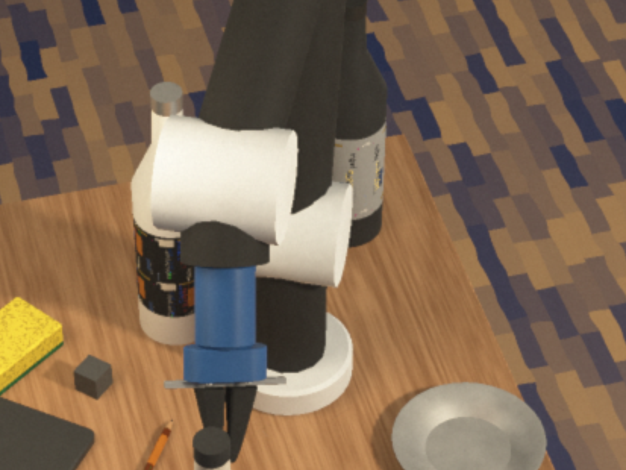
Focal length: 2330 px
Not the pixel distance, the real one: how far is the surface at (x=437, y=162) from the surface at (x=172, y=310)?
Estimated: 3.9 feet.
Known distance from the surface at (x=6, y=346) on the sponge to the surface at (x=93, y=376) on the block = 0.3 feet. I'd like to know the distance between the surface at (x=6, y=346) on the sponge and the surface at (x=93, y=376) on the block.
0.3 feet, as you mentioned.
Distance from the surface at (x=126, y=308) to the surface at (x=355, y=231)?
Straight line: 0.8 feet.
